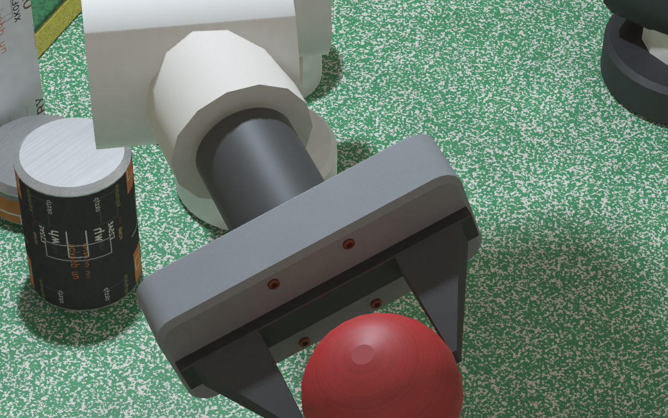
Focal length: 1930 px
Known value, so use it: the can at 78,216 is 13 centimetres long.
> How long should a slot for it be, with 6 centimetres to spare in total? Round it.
Going by the figure you gave, it's 19 centimetres.
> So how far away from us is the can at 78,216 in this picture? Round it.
Seen from the camera, the can at 78,216 lies at a depth of 124 centimetres.
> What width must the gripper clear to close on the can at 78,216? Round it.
The true width of the can at 78,216 is 7 centimetres.
